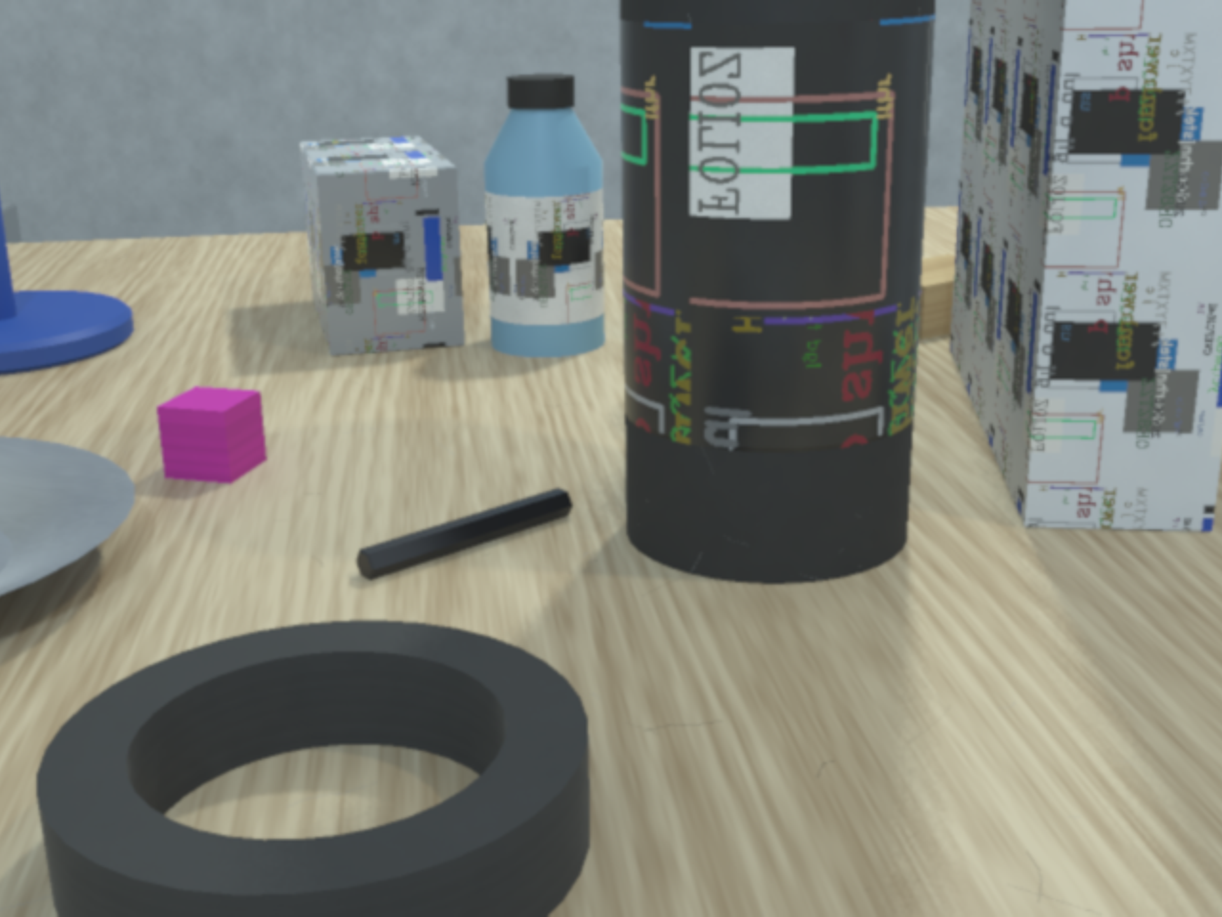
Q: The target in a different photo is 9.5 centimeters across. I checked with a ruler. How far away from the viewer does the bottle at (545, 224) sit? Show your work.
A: Physical size ≈ 5.2 cm
Opposite edges: (485, 217), (602, 213)
Size in pixels = √((602 − 485)² + (217 − 213)²) = 117 px
Focal length ≈ 1500 px
Distance = focal length × physical size ÷ size in pixels = 1500 × 5.2 ÷ 117 = 66.7 cm
